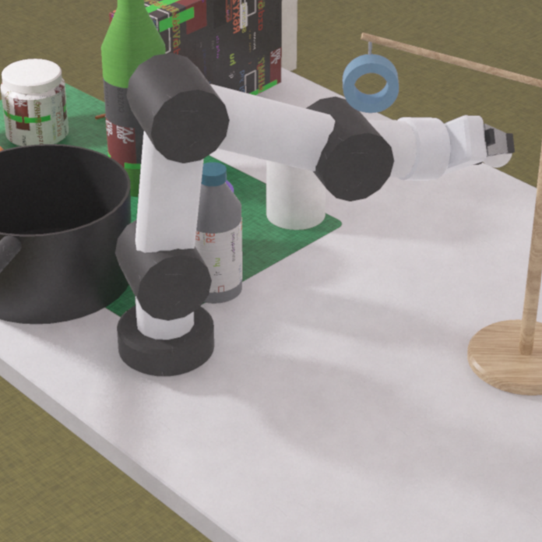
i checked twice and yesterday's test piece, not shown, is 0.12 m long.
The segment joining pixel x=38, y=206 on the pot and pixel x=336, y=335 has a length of 0.41 m.
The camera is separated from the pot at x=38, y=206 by 1.76 m.
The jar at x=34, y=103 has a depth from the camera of 1.91 m.
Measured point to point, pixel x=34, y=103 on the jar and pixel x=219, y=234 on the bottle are 0.43 m apart.
